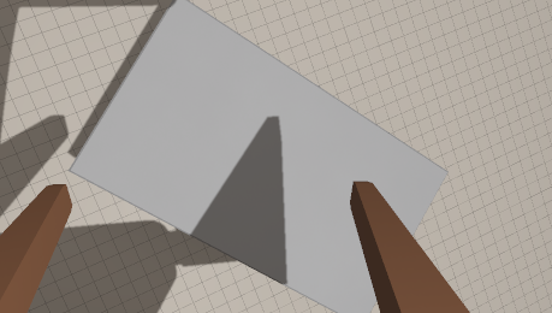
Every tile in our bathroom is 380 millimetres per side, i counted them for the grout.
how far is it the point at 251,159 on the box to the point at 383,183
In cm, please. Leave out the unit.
6.7
